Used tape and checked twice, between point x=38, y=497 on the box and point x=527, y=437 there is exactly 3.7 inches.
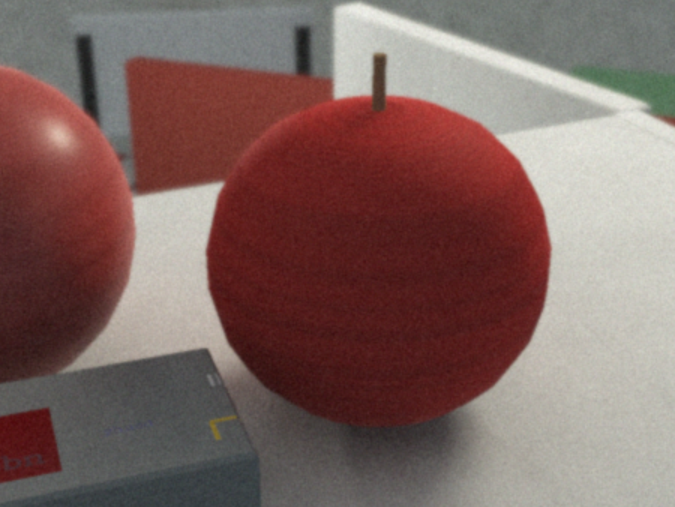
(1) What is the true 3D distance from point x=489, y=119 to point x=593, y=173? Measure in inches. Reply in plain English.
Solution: The vector from point x=489, y=119 to point x=593, y=173 has a length of 4.4 inches.
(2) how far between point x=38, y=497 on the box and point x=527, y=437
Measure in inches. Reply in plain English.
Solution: Straight-line distance, point x=38, y=497 on the box to point x=527, y=437: 3.7 inches.
